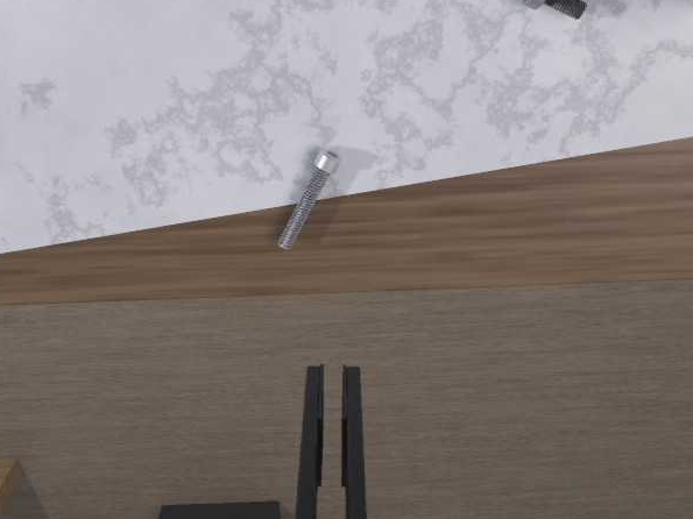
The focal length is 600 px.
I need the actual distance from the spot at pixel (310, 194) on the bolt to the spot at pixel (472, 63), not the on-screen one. 0.1 m.
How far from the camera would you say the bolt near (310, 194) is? 0.302 m.
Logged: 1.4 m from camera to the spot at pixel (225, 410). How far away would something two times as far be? 2.8 m.
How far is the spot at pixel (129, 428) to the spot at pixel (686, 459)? 1.382 m.
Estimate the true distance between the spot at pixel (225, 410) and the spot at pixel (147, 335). 0.263 m.
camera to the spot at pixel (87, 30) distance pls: 0.268 m.
